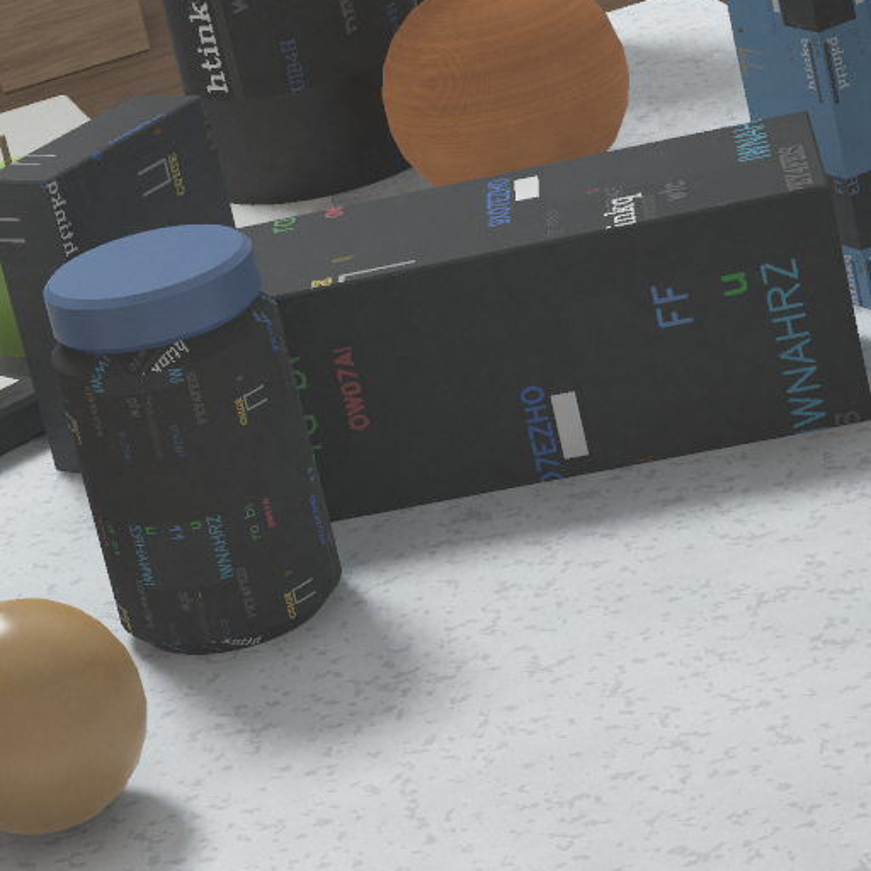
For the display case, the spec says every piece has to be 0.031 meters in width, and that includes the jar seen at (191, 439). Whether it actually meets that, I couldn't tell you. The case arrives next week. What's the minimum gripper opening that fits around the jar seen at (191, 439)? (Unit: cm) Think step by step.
Distance from the camera ≈ 98.4 cm
Endpoints: (80, 468), (302, 412)
Span in the image = √((302 − 80)² + (468 − 412)²) = 229 px
Focal length ≈ 3790 px
Actual span = distance from the camera × span in the image ÷ focal length = 98.4 × 229 ÷ 3790 = 5.9 cm
